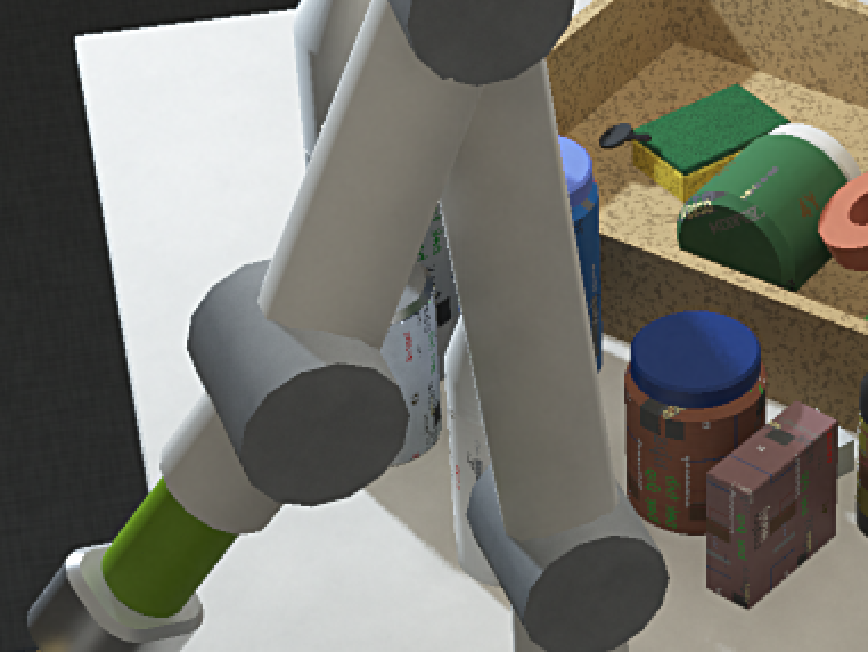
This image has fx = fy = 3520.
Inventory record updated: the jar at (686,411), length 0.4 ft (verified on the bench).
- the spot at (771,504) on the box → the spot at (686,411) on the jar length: 0.2 ft
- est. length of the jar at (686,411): 0.4 ft
